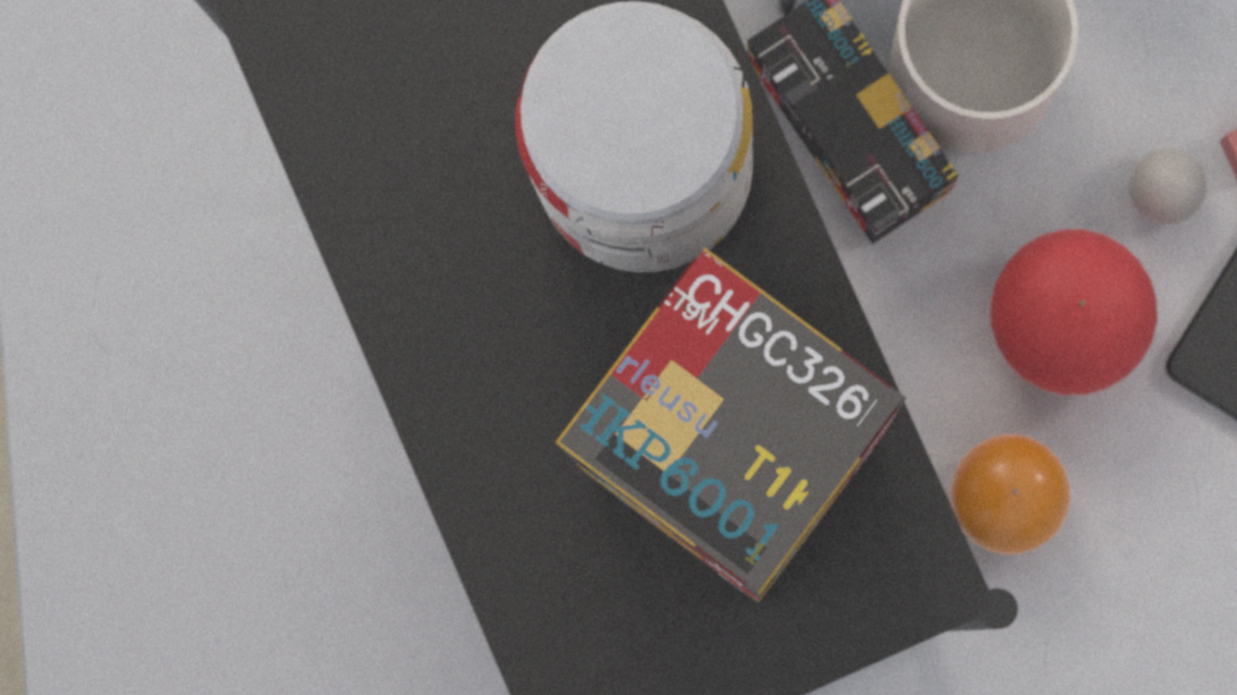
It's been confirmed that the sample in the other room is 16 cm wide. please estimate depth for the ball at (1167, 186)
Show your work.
Real span ≈ 3.9 cm
Edge pixels: (1128, 185), (1205, 185)
Apparent span = 1205 − 1128 = 77 px
Focal length ≈ 3270 px
Distance = focal length × real span ÷ apparent span = 3270 × 3.9 ÷ 77 = 165.6 cm
